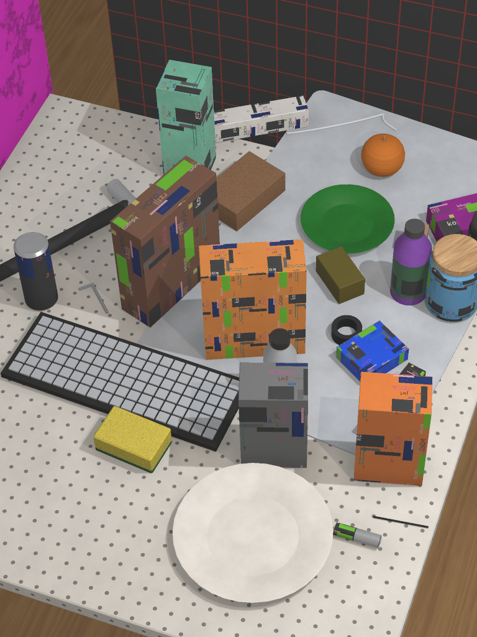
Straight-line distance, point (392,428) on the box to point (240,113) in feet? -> About 2.5ft
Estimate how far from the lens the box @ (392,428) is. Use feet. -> About 6.6ft
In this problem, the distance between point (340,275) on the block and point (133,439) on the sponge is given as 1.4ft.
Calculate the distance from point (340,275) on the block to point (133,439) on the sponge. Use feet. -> 1.4ft
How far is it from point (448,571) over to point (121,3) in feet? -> About 4ft
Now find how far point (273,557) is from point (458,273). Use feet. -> About 1.7ft
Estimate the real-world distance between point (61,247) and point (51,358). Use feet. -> About 0.7ft
